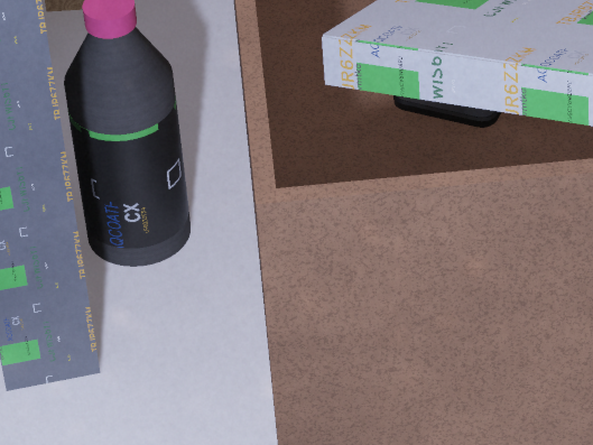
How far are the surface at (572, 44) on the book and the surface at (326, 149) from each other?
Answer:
0.3 metres
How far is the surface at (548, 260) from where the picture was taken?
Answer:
1.25 metres
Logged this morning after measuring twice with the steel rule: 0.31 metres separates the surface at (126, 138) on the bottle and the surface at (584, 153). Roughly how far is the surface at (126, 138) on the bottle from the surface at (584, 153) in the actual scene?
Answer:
0.31 metres
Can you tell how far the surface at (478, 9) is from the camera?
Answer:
1.39 metres
